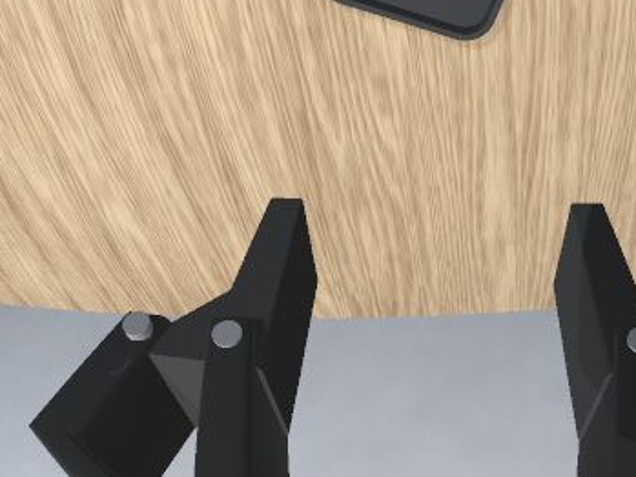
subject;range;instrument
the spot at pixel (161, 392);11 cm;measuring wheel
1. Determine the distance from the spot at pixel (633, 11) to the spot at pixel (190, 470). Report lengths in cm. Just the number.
72.8
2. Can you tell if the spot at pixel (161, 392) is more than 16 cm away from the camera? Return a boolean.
False
